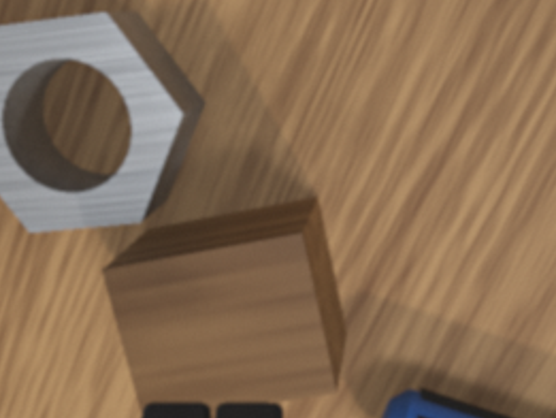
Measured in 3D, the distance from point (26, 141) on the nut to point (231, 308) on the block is 5.5 centimetres.
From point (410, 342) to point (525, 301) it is 2.5 centimetres.
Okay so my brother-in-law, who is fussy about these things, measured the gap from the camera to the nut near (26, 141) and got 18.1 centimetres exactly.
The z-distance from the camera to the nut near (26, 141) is 18.1 centimetres.
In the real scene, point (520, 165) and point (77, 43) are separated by 8.8 centimetres, point to point.
